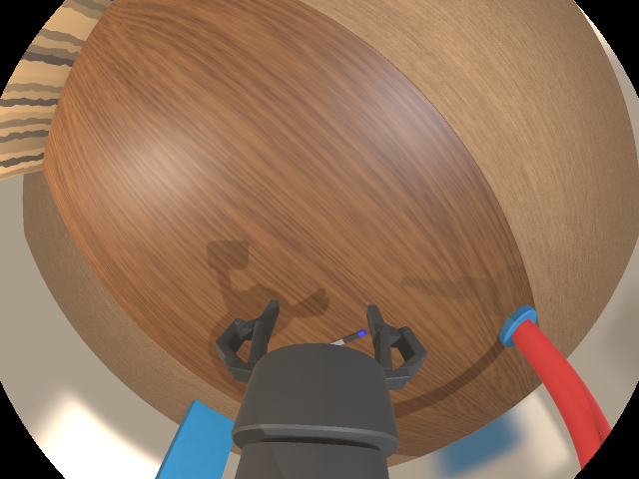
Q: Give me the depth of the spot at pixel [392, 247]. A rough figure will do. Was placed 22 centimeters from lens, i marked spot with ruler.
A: 22 centimeters.
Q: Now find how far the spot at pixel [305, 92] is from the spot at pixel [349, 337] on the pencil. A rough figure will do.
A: ~28 centimeters.
